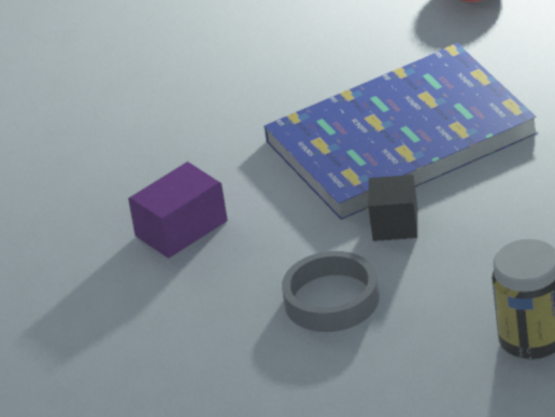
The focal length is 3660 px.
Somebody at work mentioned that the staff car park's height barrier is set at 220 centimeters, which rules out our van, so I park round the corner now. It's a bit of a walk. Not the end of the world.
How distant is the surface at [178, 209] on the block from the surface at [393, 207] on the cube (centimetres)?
21 centimeters
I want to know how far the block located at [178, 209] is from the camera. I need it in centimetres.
357 centimeters
